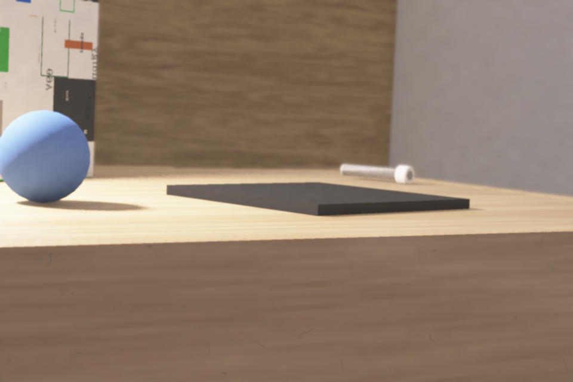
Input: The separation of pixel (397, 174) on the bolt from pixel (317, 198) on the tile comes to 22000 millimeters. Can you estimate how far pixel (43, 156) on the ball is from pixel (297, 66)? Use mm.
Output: roughly 3921 millimeters
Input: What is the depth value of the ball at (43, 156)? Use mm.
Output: roughly 384 millimeters
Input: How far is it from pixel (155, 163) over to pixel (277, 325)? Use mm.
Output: roughly 3671 millimeters
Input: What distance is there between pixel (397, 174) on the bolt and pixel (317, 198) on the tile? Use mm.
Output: It looks closer to 168 millimeters, so I'd double-check that 22000 millimeters.
